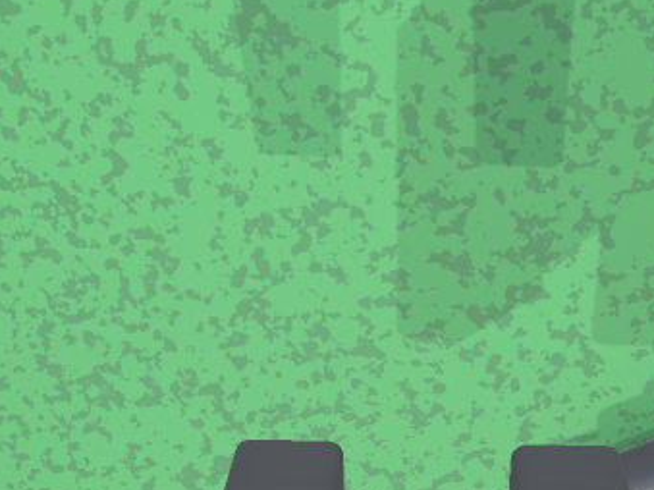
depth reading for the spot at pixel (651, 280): 13 cm.
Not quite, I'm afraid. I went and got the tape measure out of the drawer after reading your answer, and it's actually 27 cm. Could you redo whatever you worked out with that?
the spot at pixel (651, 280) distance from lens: 27 cm.
